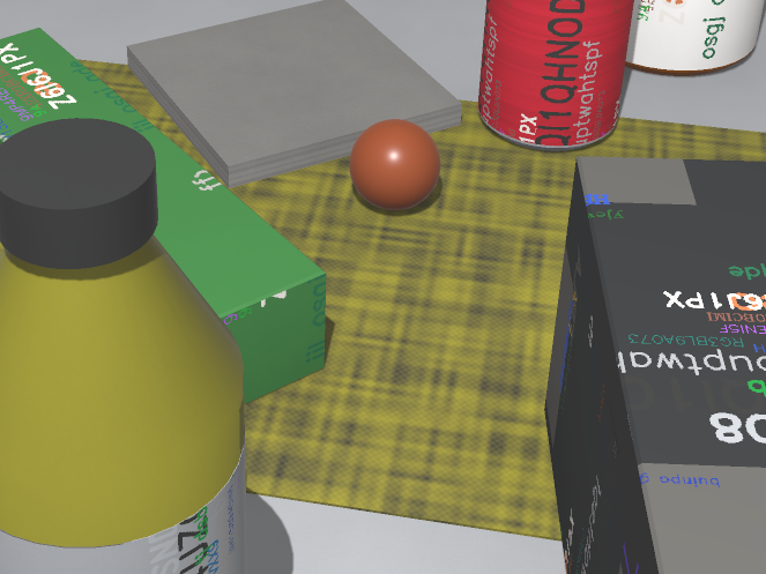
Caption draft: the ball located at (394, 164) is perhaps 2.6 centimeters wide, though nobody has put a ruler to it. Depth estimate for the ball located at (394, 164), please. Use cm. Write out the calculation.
Physical size ≈ 3.1 cm
Opposite edges: (363, 132), (426, 196)
Apparent size = √((426 - 363)² + (196 - 132)²) = 90 px
Focal length ≈ 1570 px
Depth = focal length × physical size / apparent size = 1570 × 3.1 / 90 = 54.1 cm
